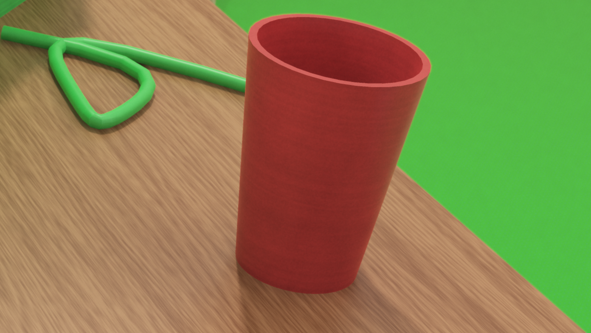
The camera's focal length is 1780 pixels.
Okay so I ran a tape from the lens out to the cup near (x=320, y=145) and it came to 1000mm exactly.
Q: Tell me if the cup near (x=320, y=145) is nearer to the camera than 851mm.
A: no
